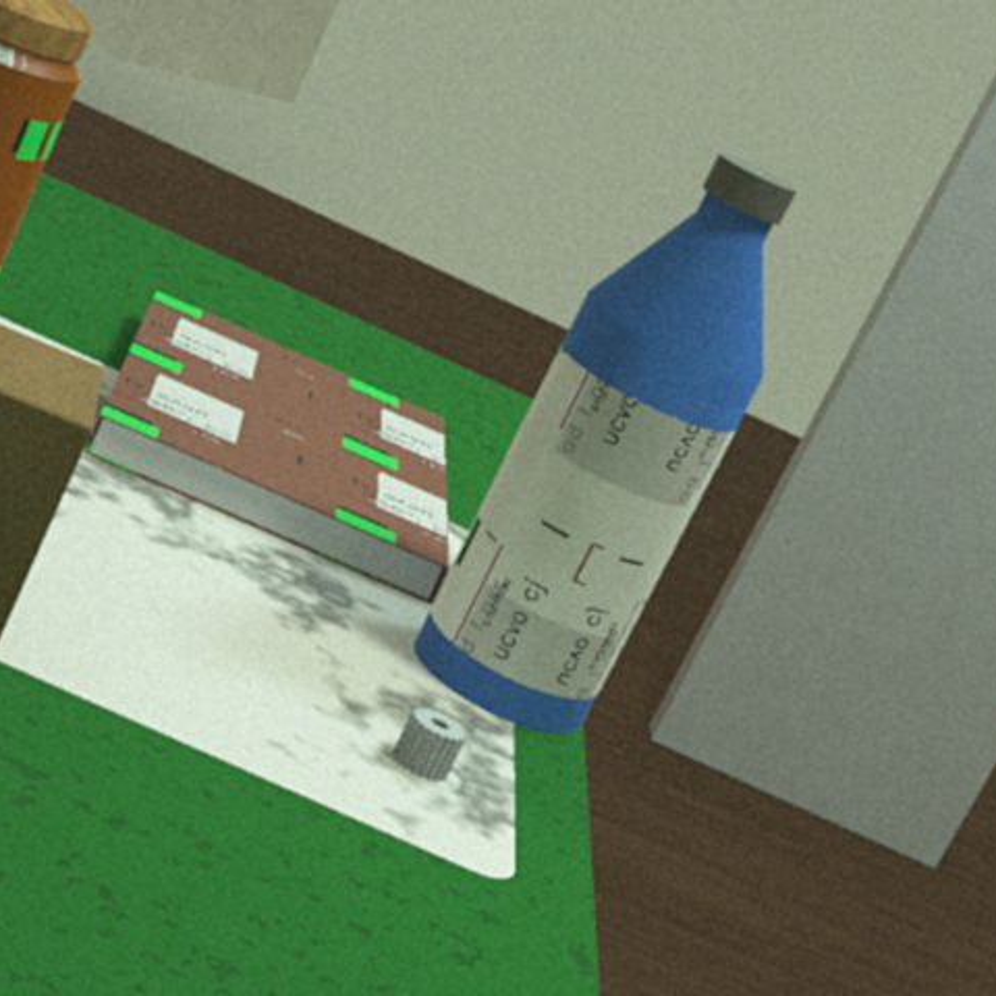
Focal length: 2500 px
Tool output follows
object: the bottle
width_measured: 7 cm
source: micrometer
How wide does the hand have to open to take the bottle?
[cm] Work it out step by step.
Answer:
Real size ≈ 7.0 cm, as given
No estimate is needed, so the answer is 7.0 cm.
